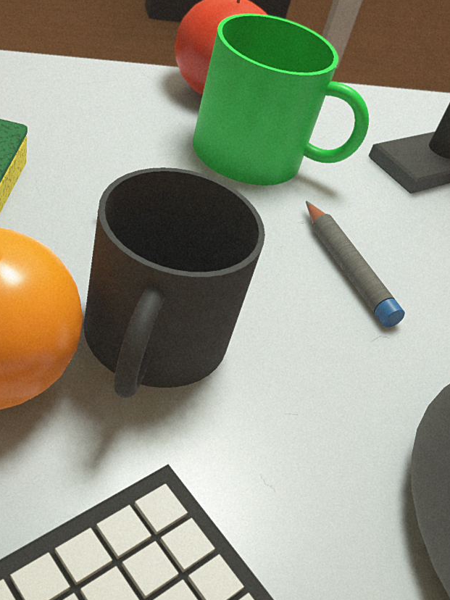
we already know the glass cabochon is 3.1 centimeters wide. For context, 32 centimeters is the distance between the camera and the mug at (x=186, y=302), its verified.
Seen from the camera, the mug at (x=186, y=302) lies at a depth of 32 centimeters.
